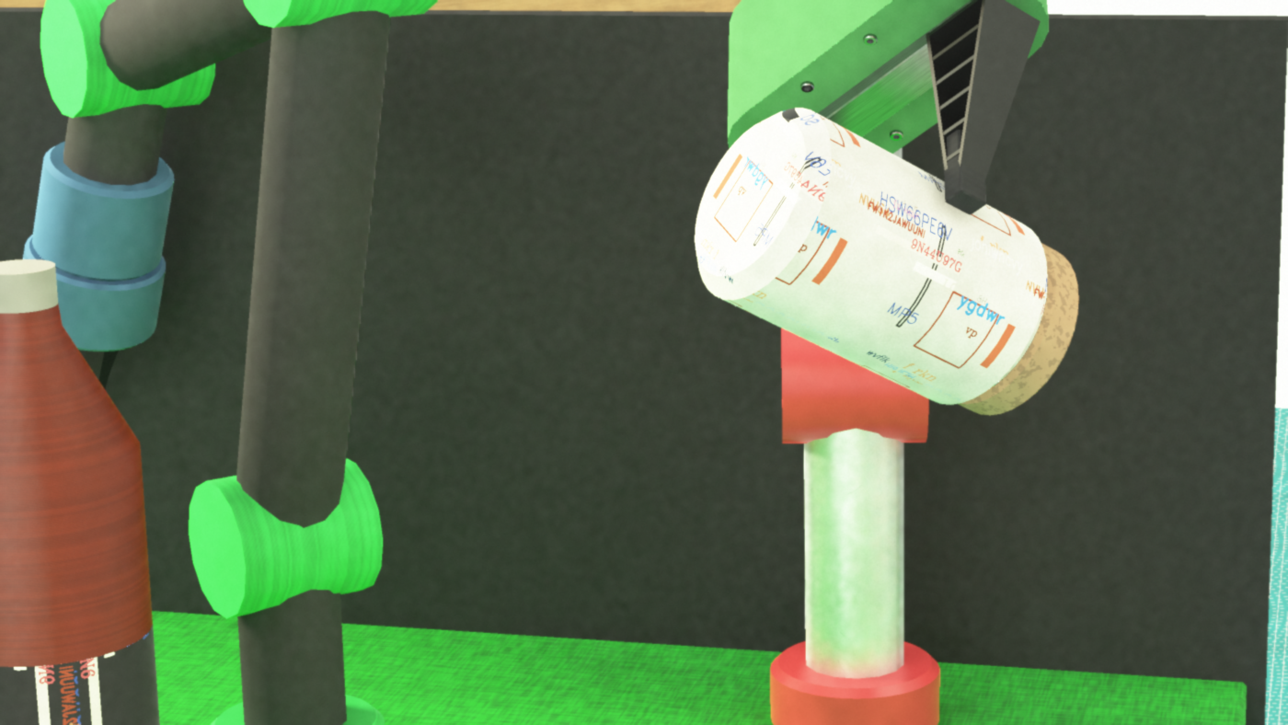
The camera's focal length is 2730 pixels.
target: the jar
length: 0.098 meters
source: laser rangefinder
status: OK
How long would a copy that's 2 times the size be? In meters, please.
0.196 meters.

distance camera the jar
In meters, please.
0.645 meters.

